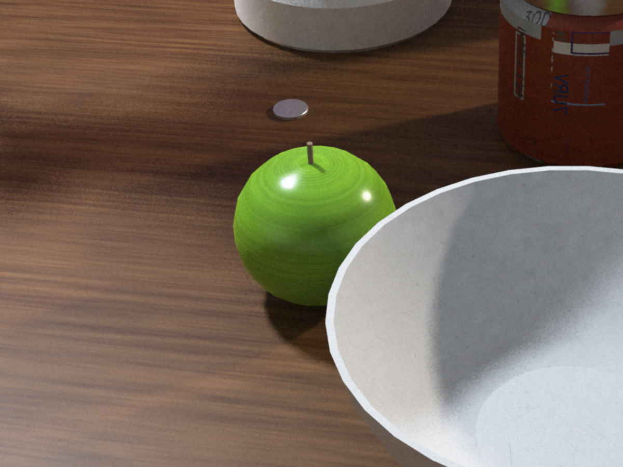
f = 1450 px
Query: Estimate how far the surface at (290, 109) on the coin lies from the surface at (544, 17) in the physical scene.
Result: 16.4 centimetres
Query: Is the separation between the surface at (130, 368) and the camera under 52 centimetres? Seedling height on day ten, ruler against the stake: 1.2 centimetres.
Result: nope
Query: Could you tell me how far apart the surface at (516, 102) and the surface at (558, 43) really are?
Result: 4.7 centimetres
